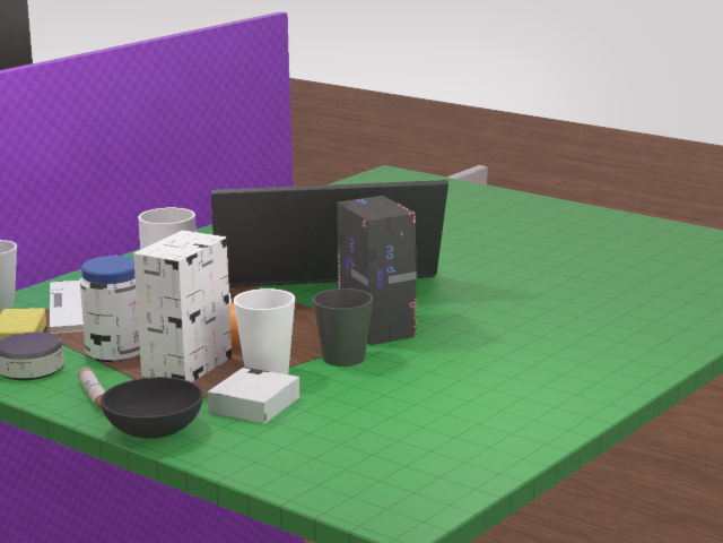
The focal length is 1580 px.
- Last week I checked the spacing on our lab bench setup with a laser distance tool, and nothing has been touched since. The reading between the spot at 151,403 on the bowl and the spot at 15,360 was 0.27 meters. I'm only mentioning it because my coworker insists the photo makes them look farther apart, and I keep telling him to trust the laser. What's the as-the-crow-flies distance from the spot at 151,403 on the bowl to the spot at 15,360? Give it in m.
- 0.27 meters.
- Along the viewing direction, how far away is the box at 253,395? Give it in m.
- Approximately 2.36 meters.
